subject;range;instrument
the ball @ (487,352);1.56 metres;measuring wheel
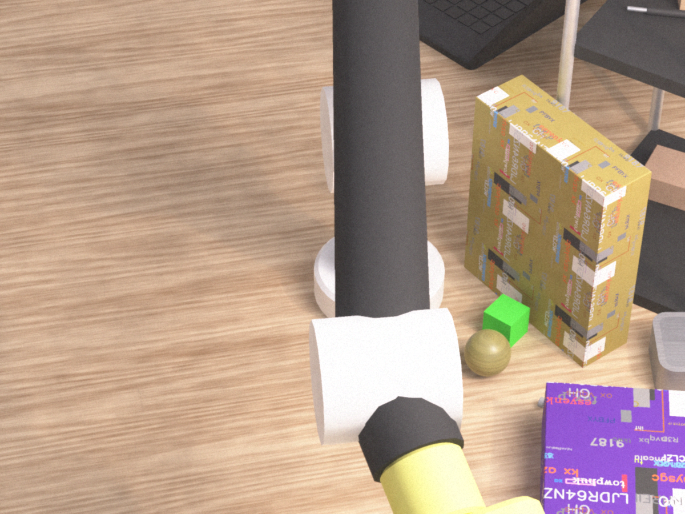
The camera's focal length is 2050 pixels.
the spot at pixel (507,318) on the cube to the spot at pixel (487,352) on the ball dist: 0.05 metres
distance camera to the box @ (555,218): 1.54 metres
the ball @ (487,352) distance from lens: 1.56 metres
